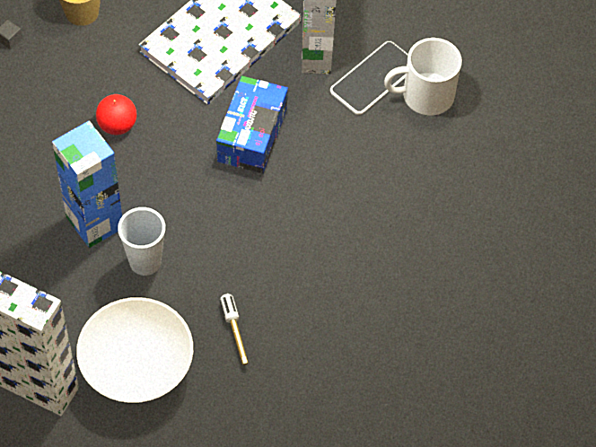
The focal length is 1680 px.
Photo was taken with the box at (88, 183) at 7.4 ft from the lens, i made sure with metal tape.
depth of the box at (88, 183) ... 7.4 ft
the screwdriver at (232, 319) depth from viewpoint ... 7.6 ft
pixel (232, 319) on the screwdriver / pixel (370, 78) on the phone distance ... 1.5 ft
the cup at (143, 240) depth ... 7.8 ft
